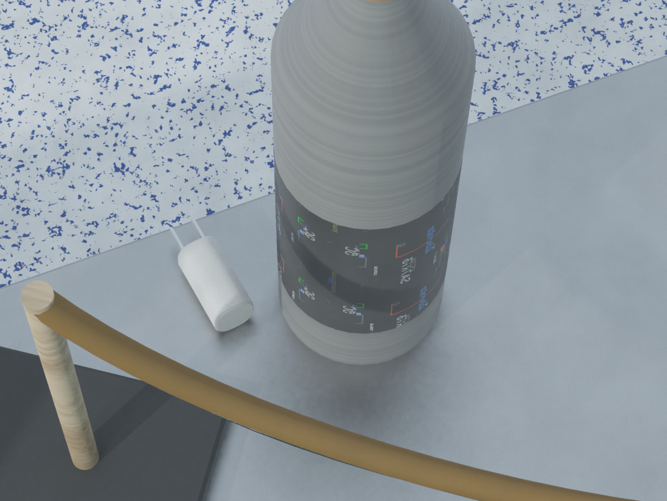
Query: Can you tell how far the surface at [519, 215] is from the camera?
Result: 104.8 cm.
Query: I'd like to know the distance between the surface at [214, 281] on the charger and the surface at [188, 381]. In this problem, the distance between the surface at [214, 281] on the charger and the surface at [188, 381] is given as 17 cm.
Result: 17 cm.
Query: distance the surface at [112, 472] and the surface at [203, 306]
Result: 10.4 cm.
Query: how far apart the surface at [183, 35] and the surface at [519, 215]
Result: 86.6 cm.
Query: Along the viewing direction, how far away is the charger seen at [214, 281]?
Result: 100.5 cm.
